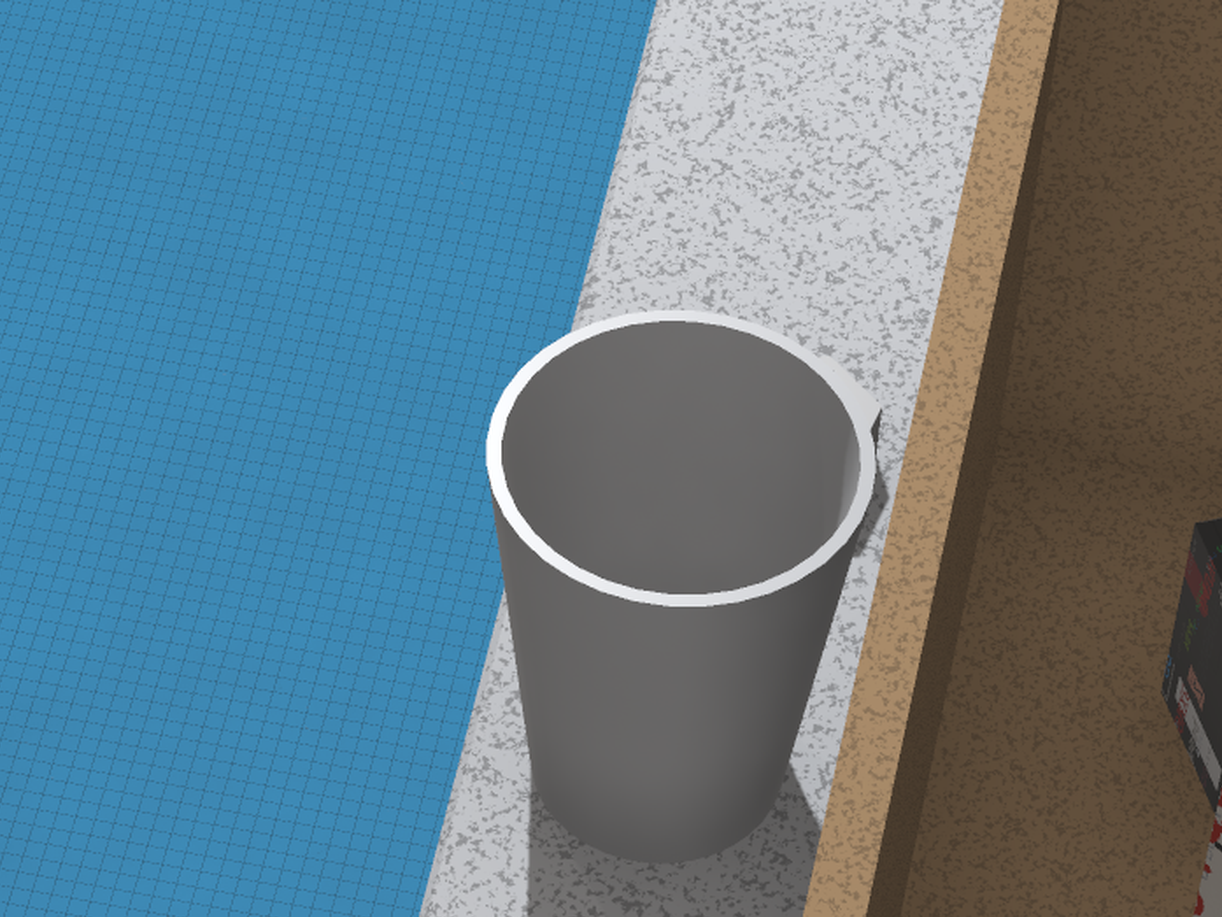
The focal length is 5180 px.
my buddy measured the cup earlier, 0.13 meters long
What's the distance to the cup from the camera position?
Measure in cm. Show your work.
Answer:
Actual size = 13.0 cm (your figure)
Edge pixels: (566, 828), (725, 315)
Apparent size = √((725 − 566)² + (828 − 315)²) = 537 px
Distance = focal length × actual size ÷ apparent size = 5180 × 13.0 ÷ 537 = 125.4 cm
